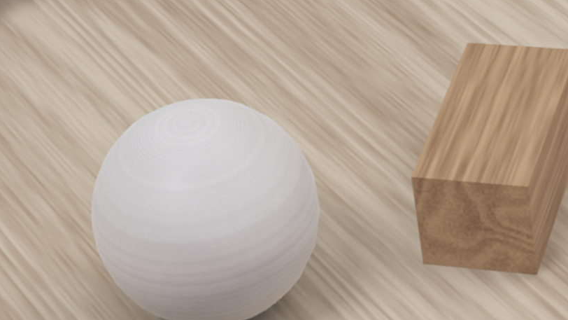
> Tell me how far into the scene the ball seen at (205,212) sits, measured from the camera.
Its depth is about 531mm.
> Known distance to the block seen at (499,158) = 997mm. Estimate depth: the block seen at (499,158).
According to the information above, 997mm.
